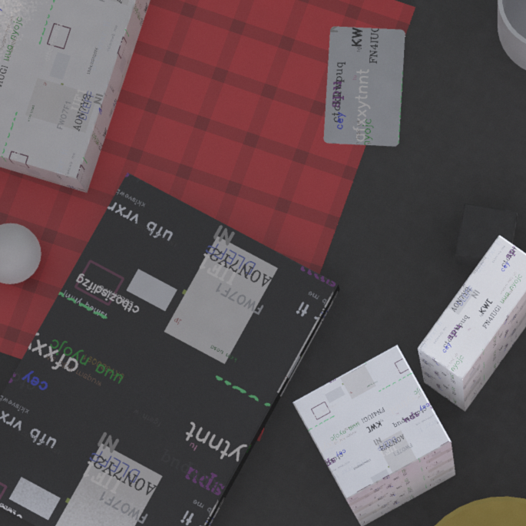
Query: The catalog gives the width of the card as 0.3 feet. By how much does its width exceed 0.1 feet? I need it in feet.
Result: 0.2
